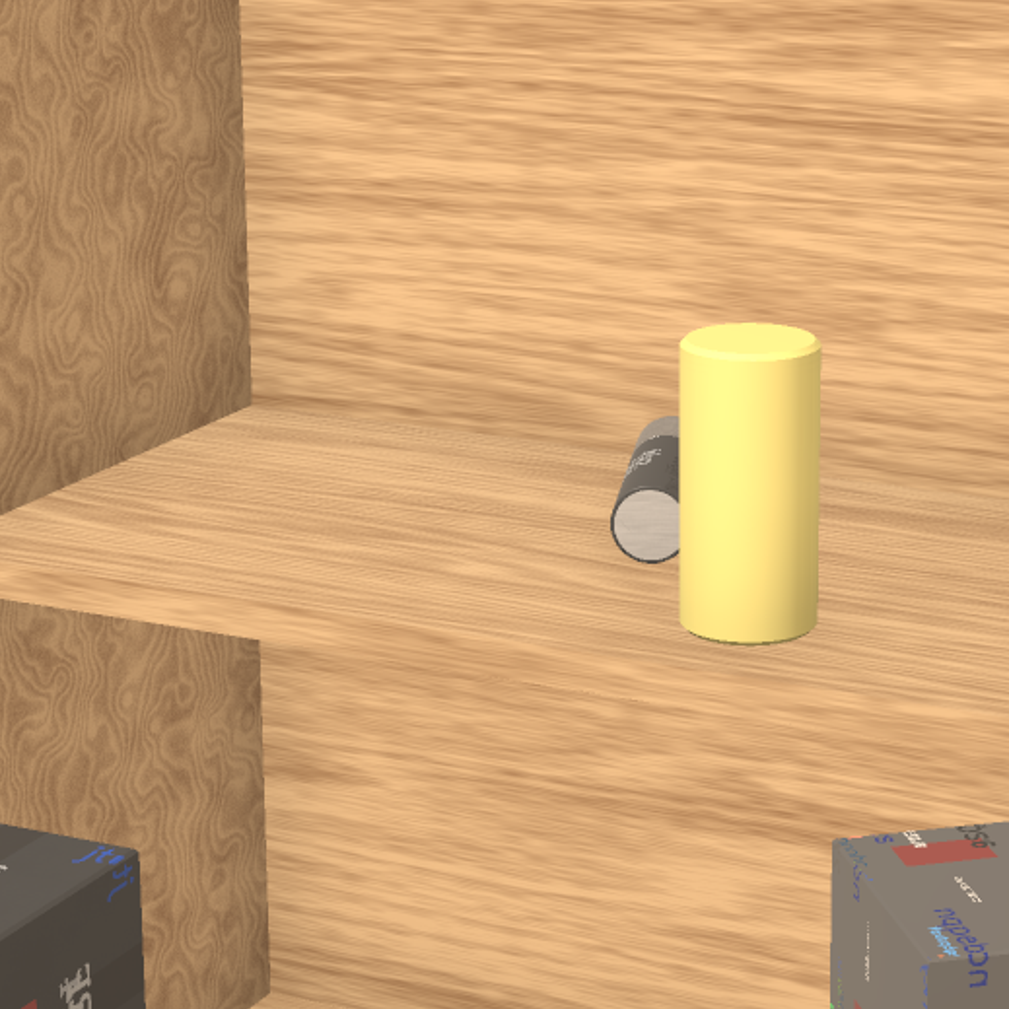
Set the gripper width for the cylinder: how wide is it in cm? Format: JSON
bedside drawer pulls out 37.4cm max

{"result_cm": 3.3}

